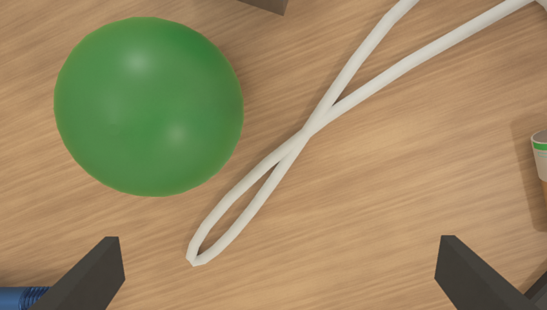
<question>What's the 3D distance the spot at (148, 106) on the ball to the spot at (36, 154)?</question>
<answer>Roughly 0.128 m</answer>
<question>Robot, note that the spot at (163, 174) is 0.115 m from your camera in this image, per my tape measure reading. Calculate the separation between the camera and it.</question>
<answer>0.115 m</answer>
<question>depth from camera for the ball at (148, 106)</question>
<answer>Roughly 0.103 m</answer>
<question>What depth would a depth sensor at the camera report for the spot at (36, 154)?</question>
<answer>Roughly 0.187 m</answer>
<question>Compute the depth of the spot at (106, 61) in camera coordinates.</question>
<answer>Roughly 0.104 m</answer>
